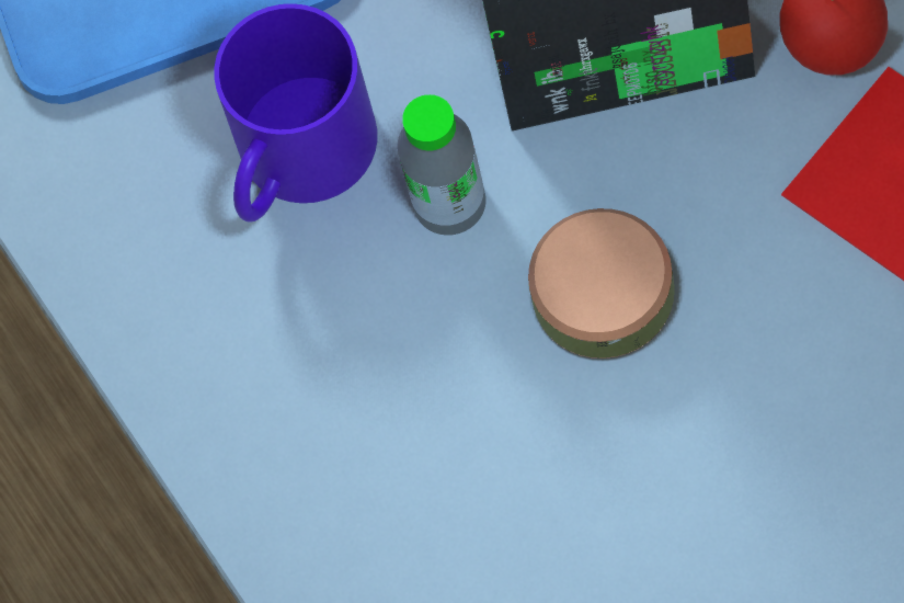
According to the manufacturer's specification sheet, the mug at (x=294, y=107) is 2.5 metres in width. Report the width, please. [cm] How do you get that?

2.5 metres can't be right, so I'll go by the picture.
Depth ≈ 266.0 cm
Opposite edges: (227, 119), (368, 97)
Apparent size = sqrt((368 - 227)^2 + (119 - 97)^2) = 143 px
Focal length ≈ 4510 px
Physical size = depth * apparent size / focal length = 266.0 * 143 / 4510 = 8.4 cm
